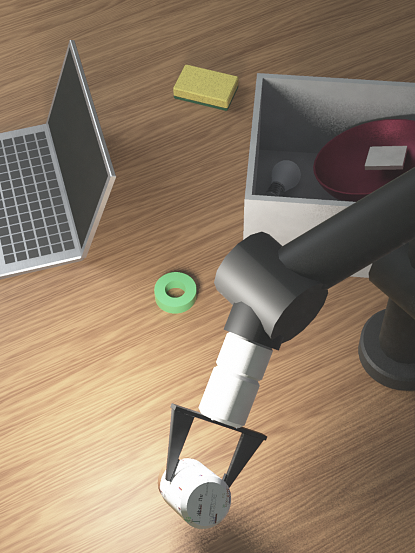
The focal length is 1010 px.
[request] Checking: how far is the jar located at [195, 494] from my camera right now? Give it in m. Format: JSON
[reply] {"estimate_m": 1.2}
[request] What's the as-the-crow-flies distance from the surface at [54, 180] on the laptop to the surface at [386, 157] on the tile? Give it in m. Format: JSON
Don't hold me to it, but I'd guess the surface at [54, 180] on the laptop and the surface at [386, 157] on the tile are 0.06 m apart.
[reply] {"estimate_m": 0.54}
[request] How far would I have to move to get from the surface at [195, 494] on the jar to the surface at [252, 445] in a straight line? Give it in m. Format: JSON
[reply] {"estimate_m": 0.11}
